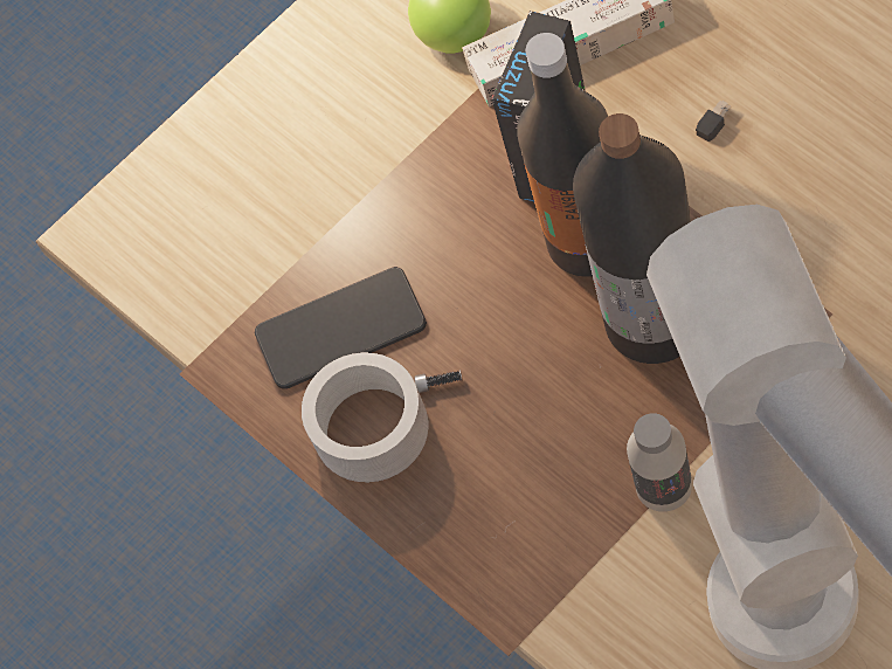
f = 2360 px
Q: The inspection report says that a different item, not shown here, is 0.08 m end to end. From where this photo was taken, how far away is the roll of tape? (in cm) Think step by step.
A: Actual size ~ 9.8 cm
Endpoints: (312, 443), (418, 391)
Size in the image = sqrt((418 - 312)**2 + (443 - 391)**2) = 118 px
Distance from the camera = focal length * actual size / size in the image = 2360 * 9.8 / 118 = 196.0 cm
